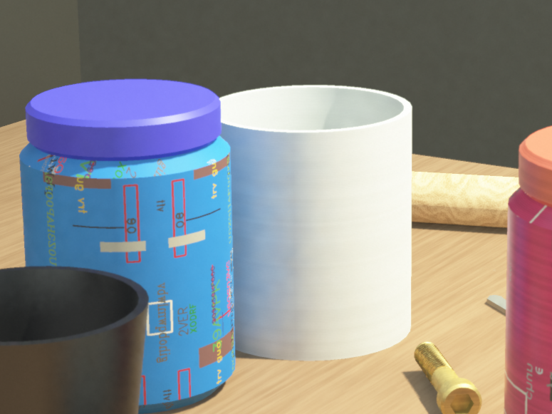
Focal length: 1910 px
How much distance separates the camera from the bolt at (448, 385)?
69.5cm
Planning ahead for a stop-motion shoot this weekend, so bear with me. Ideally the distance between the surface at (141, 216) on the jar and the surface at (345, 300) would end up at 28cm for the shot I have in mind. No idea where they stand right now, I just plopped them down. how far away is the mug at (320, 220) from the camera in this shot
74.6cm
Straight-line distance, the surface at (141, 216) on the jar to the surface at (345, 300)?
11.1cm
